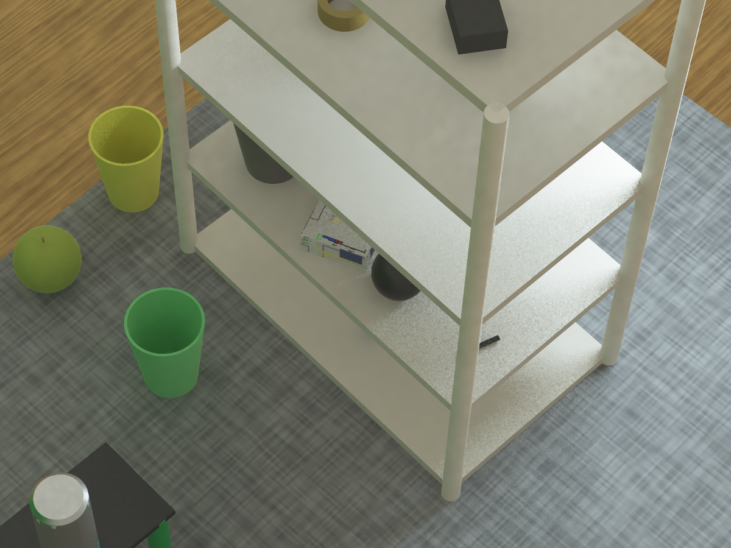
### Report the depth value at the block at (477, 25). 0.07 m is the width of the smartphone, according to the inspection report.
1.59 m.

